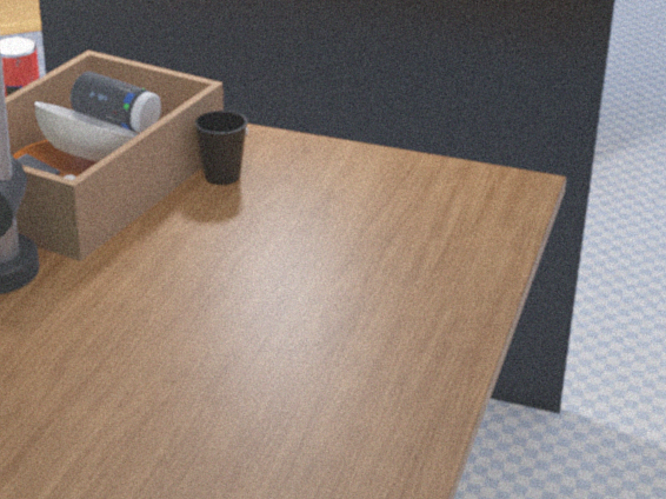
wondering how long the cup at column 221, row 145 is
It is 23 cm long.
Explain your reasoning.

True size ≈ 23.0 cm (your figure)
So the length is 23.0 cm.
